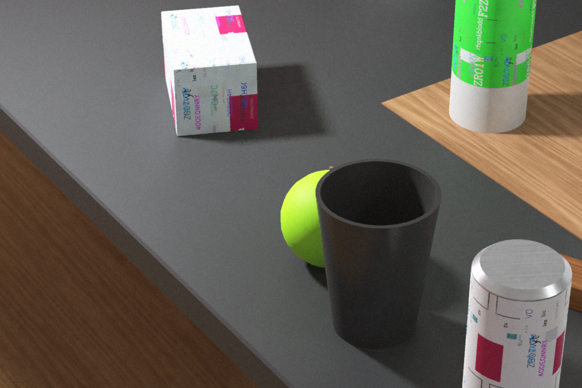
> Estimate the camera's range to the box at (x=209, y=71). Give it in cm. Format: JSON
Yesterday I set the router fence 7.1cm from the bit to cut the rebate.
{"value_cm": 113.7}
